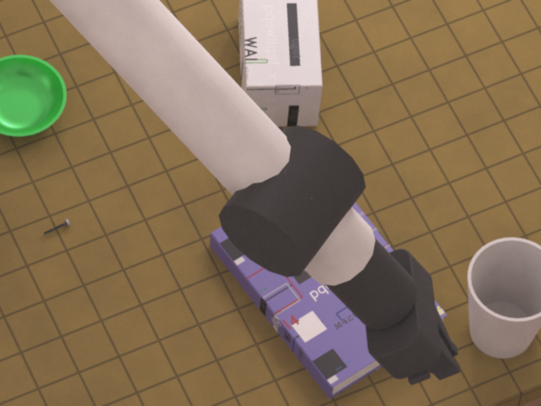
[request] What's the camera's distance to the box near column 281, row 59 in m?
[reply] approx. 2.7 m
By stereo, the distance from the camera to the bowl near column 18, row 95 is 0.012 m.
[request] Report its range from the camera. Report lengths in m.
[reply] About 2.7 m, going by the photo. Is 0.012 m a typo?
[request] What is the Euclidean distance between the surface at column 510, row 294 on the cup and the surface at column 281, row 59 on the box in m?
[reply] approx. 0.3 m
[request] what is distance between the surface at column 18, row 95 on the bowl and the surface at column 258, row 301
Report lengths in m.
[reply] approx. 0.3 m
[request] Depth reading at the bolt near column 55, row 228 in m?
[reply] approx. 2.7 m
